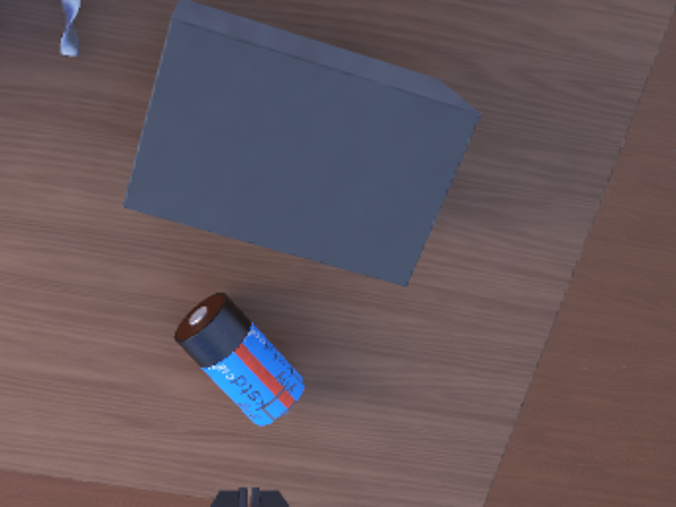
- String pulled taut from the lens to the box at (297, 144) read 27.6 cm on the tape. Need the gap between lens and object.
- 27.6 cm, going by the figure you gave.
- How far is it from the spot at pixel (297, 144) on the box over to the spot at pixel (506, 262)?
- It comes to 13 cm.
